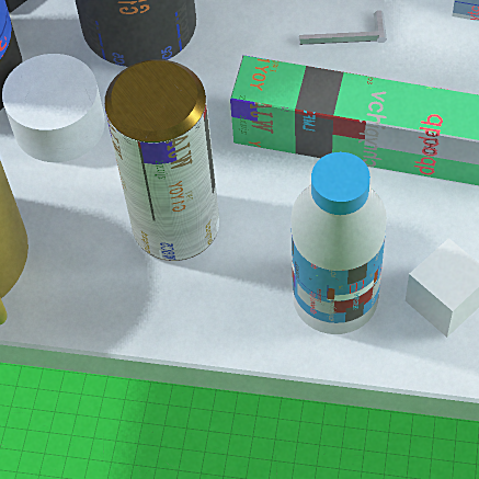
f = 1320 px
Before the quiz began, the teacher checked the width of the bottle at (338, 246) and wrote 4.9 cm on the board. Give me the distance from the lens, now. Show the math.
True size = 4.9 cm (given)
Endpoints: (292, 243), (384, 243)
Apparent size = 384 - 292 = 92 px
Distance = focal length * true size / apparent size = 1320 * 4.9 / 92 = 70.3 cm
